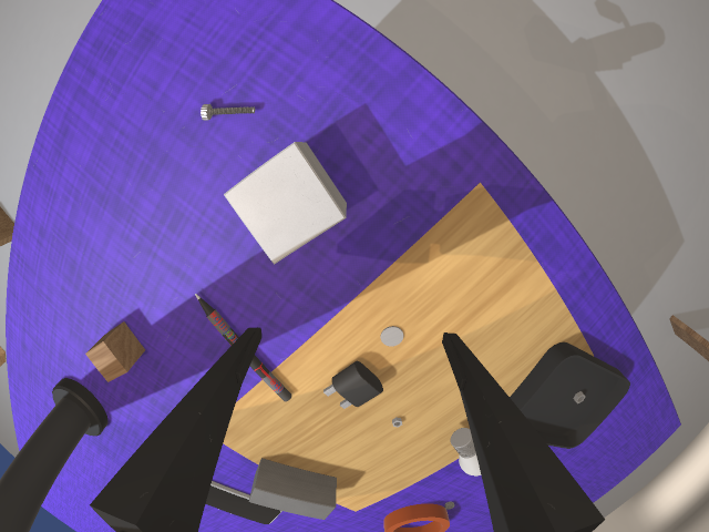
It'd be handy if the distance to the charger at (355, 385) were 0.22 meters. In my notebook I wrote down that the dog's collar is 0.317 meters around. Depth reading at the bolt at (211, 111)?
About 0.204 meters.
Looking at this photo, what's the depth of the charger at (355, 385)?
About 0.271 meters.
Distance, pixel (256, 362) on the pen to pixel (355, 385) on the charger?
About 0.089 meters.
